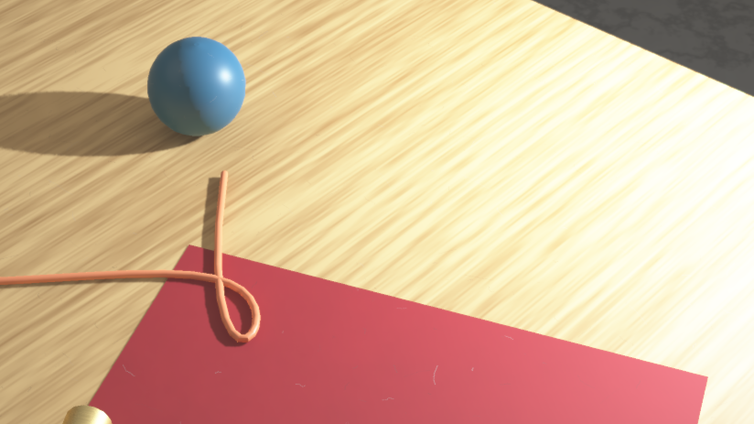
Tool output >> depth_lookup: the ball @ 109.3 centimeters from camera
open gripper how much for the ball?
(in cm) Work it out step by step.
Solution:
Distance from the camera ≈ 109.3 cm (given)
Edges: (147, 86), (244, 86)
Apparent size = 244 − 147 = 97 px
Focal length ≈ 1640 px
True size = distance from the camera × apparent size / focal length = 109.3 × 97 / 1640 = 6.5 cm
